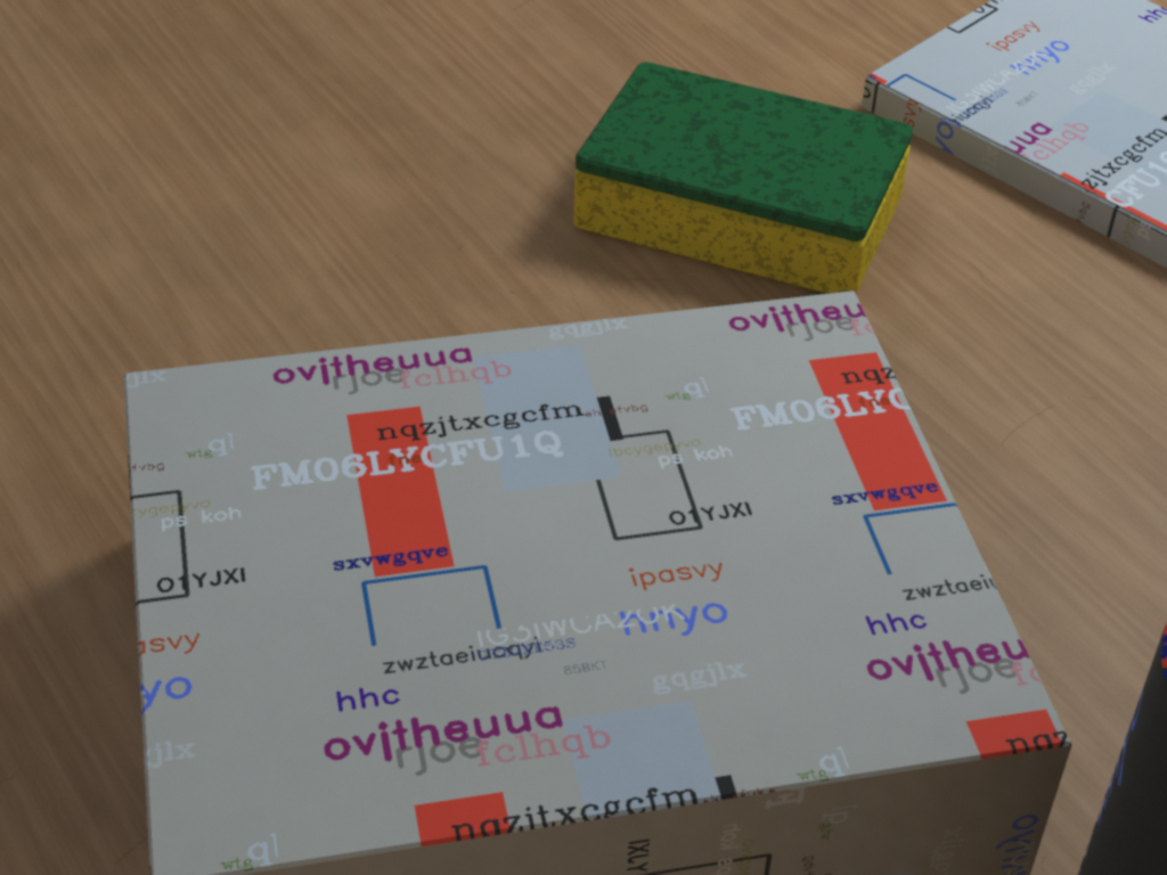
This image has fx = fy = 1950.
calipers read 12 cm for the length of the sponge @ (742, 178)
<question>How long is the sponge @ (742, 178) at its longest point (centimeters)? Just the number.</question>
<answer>12</answer>
